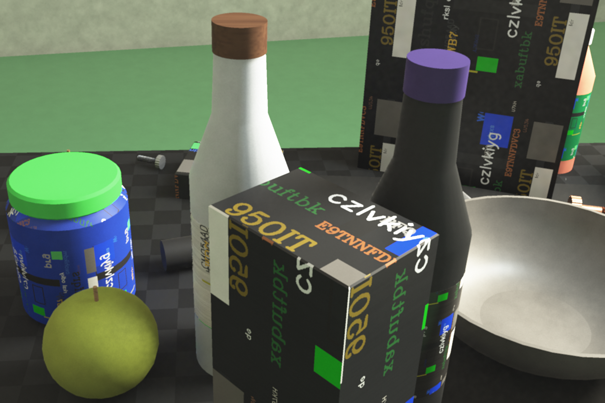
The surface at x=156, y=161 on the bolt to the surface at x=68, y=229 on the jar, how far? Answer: Approximately 263 millimeters.
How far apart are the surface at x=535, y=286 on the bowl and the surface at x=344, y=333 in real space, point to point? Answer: Approximately 325 millimeters.
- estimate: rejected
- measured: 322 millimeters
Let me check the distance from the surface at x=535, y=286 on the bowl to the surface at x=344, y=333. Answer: 322 millimeters.
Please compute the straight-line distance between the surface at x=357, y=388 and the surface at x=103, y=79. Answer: Approximately 3197 millimeters.
